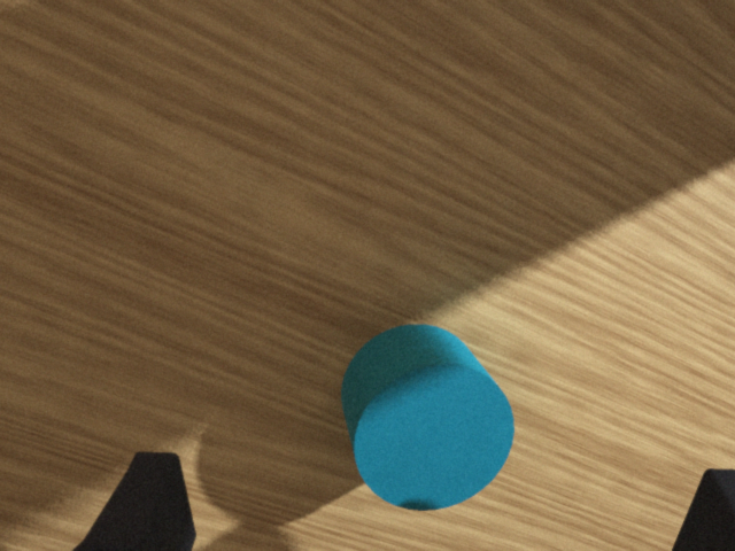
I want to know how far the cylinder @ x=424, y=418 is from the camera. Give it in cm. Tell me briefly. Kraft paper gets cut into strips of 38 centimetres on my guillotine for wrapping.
The scene depth at the cylinder @ x=424, y=418 is 12.8cm.
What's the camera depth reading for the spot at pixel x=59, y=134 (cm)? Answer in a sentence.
The distance between the lens and the spot at pixel x=59, y=134 is 12.3cm.
